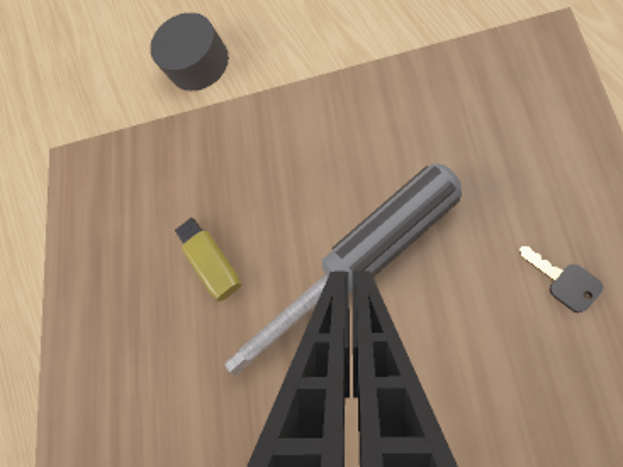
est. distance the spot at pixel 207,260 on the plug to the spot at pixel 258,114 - 3.7 inches
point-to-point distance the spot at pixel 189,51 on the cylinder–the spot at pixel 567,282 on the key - 9.6 inches
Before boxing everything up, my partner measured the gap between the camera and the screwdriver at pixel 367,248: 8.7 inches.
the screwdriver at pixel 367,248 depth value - 8.7 inches
